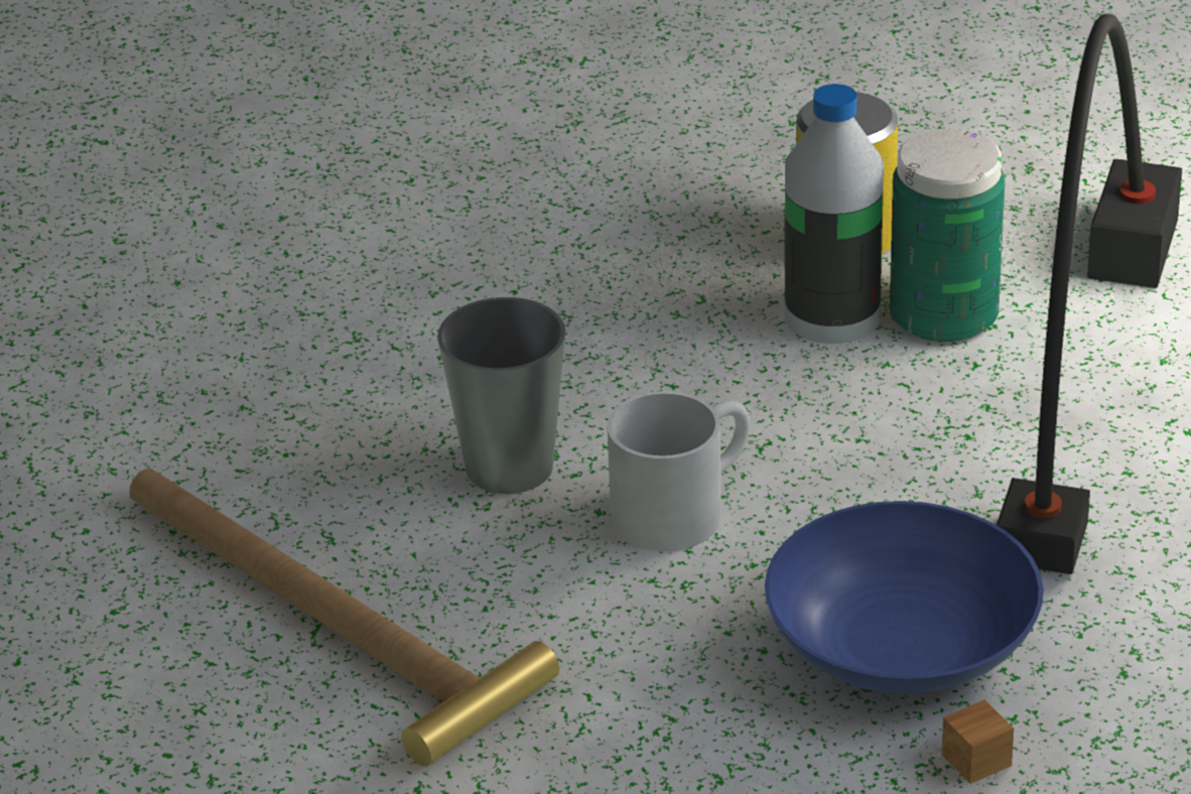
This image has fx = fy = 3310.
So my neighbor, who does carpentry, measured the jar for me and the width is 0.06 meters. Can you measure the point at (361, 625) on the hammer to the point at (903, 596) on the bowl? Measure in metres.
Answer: 0.27
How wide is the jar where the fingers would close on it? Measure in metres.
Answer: 0.06
